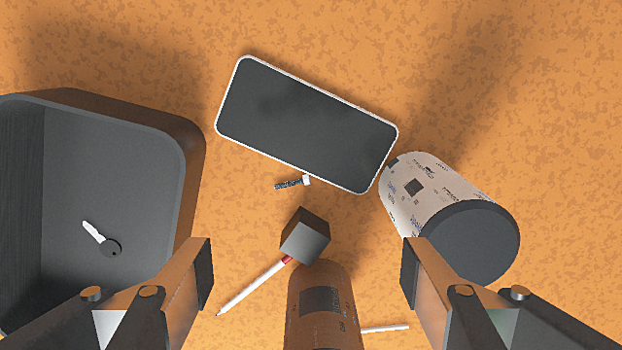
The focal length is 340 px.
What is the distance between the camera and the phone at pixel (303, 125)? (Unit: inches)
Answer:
11.7 inches
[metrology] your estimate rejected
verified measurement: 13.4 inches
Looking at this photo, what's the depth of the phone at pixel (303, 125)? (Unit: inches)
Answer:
13.4 inches
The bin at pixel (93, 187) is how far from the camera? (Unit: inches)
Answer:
14.3 inches
